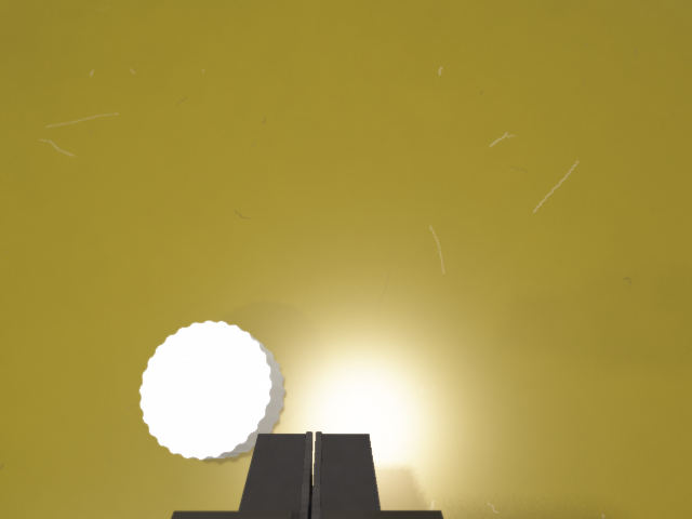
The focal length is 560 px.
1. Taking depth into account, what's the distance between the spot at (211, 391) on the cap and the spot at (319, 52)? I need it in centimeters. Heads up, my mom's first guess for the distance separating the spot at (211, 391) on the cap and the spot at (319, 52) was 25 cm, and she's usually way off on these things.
approx. 20.4 centimetres
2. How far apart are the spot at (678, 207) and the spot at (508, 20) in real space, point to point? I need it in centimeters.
approx. 14 centimetres
